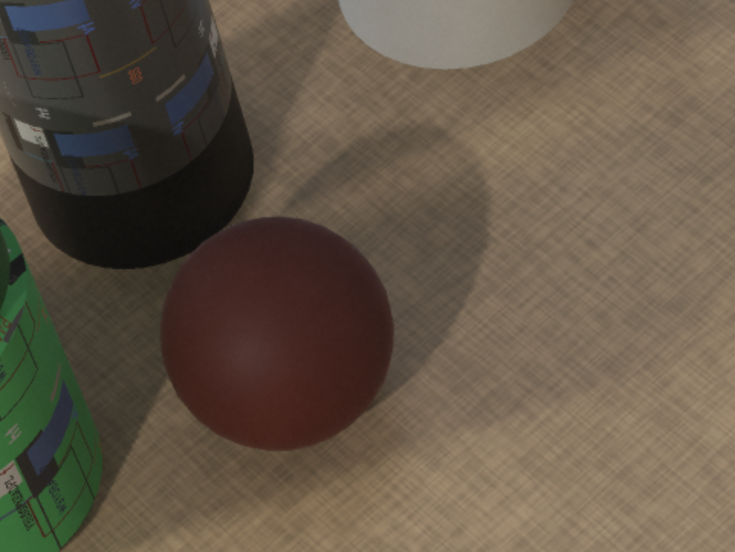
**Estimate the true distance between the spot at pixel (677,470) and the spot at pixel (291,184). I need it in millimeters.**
Around 167 mm, point to point.

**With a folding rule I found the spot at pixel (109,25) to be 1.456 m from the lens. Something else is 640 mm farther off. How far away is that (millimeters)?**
Going by the figure you gave, it's 2096 mm.

